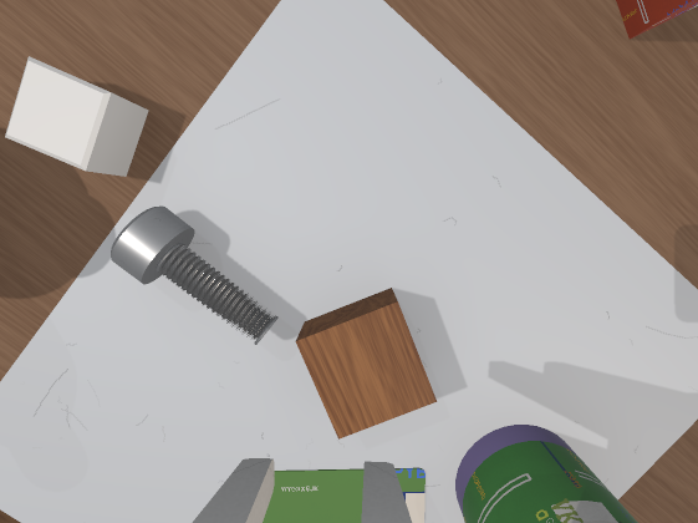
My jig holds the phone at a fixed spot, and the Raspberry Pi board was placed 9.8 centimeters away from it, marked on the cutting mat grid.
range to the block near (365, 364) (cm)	16.7
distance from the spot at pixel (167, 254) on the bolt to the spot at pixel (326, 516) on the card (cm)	15.2
